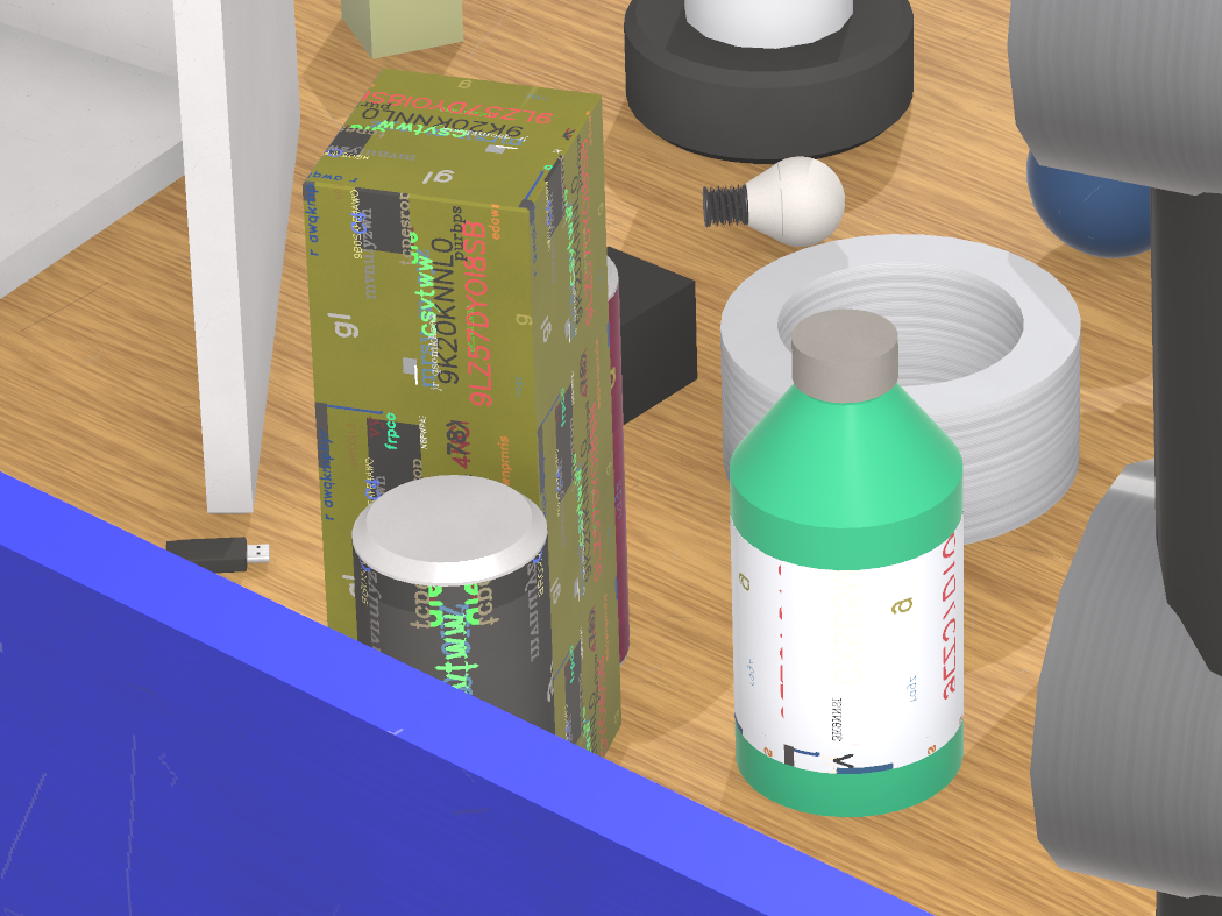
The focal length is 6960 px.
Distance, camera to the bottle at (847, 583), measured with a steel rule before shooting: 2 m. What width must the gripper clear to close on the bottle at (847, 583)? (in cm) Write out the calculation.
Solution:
Distance from the camera ≈ 200.0 cm (from the question)
Opposite edges: (731, 562), (963, 562)
Apparent size = 963 − 731 = 232 px
Real size = distance from the camera × apparent size / focal length = 200.0 × 232 / 6960 = 6.7 cm
